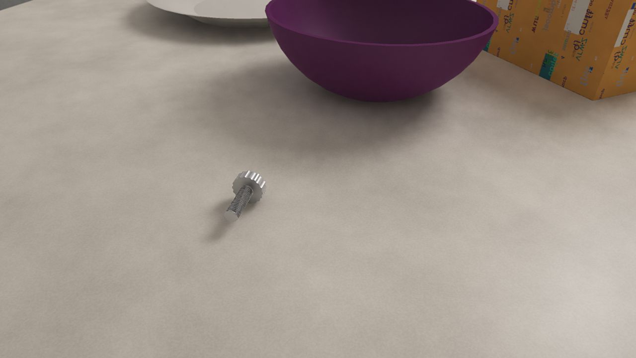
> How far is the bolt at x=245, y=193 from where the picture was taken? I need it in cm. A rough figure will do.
around 19 cm
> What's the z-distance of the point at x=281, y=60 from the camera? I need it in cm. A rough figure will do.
around 36 cm
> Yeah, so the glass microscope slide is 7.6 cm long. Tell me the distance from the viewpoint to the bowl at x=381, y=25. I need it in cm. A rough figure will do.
around 36 cm
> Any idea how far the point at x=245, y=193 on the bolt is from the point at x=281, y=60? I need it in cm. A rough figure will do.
around 19 cm
